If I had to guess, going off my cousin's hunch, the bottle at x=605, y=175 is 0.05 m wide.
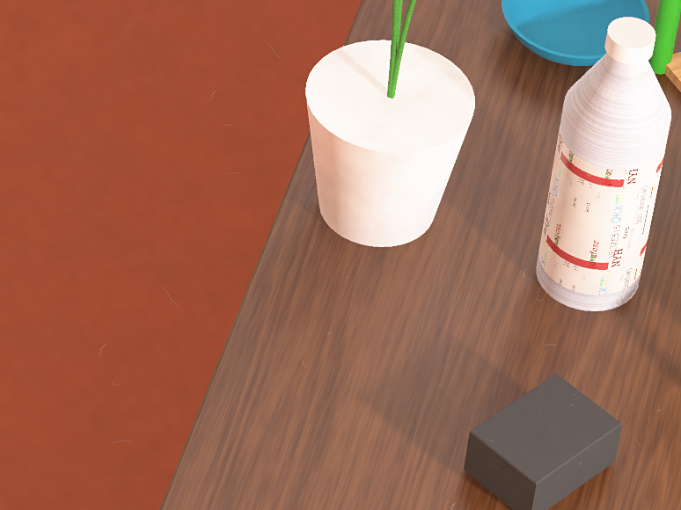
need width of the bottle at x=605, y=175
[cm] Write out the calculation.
Depth: about 215.2 cm
Edges: (555, 153), (660, 173)
Size in the image = sqrt((660 - 555)^2 + (173 - 153)^2) = 107 px
Focal length: about 3410 px
Physical size = depth * size in the image / focal length = 215.2 * 107 / 3410 = 6.8 cm
